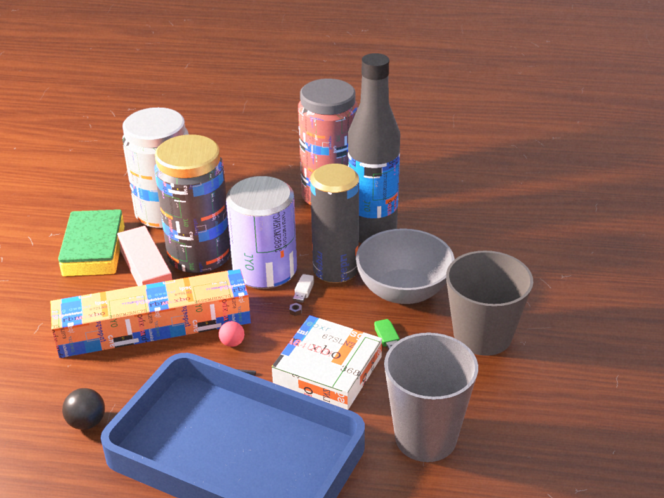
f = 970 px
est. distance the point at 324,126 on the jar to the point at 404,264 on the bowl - 18.9 cm
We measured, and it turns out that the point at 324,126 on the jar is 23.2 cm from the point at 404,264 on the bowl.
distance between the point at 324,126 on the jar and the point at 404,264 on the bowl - 23.2 cm
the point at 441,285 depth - 129.3 cm
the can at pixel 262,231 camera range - 129 cm
